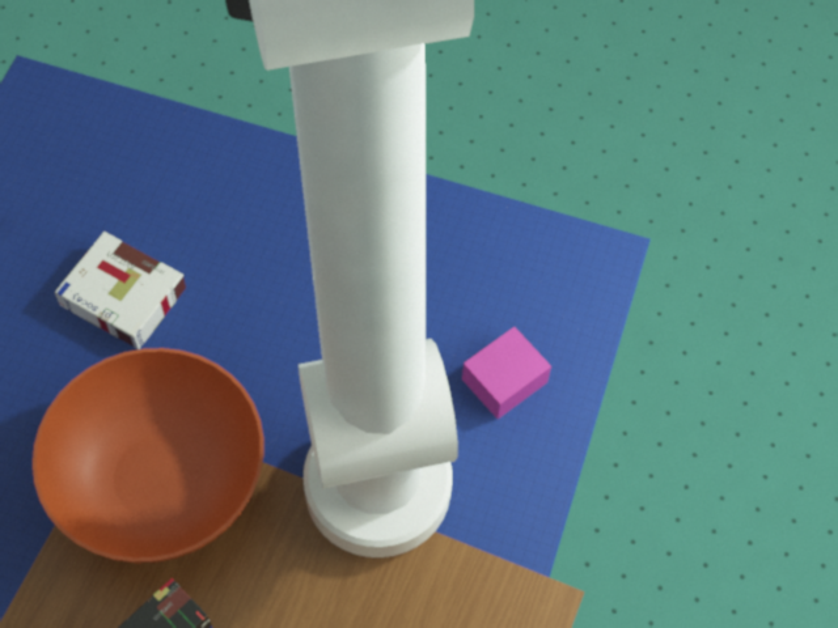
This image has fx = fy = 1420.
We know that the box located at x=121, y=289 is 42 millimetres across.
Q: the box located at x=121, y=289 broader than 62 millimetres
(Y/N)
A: N.
